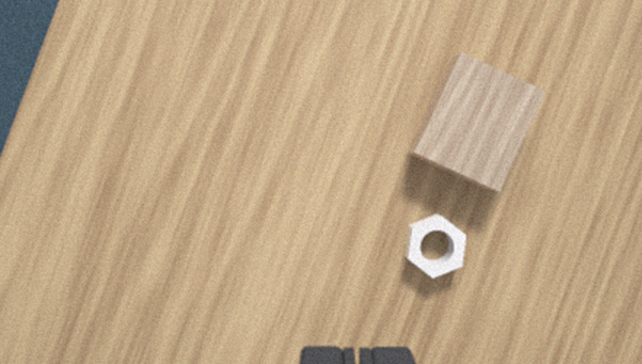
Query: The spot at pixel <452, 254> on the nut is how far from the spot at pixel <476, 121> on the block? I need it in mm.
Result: Looks like 48 mm.
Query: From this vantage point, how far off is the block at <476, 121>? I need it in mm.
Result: 241 mm, roughly.
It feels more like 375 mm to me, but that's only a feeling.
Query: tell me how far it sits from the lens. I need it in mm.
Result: It's about 241 mm away.
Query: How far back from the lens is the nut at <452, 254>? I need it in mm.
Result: The camera is 252 mm from the nut at <452, 254>.
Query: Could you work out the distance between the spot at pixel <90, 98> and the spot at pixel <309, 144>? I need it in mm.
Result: I'd say 83 mm.
